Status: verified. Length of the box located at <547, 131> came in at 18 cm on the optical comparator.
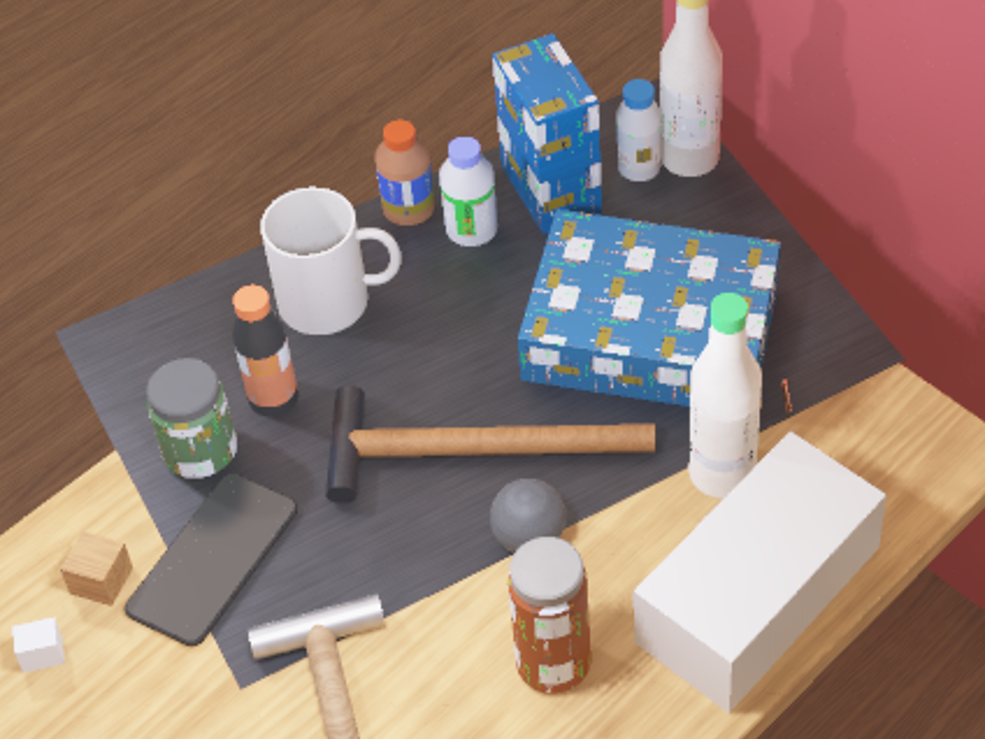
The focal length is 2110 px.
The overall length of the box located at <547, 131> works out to 18 cm.
